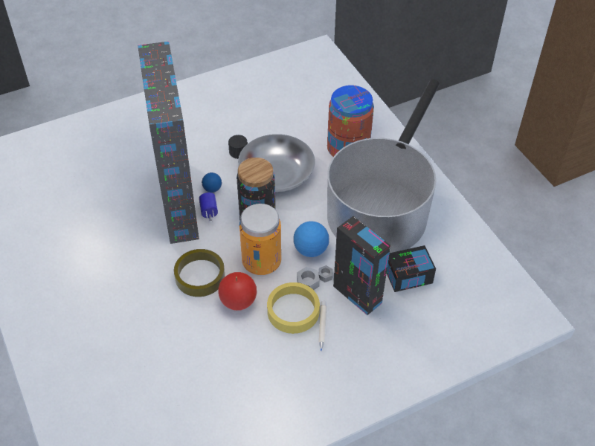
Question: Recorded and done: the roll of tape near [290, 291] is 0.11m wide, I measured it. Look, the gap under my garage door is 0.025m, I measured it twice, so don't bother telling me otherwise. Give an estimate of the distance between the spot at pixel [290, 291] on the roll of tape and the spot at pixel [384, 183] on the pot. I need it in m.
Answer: 0.39m

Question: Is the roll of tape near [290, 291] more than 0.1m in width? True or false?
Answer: True

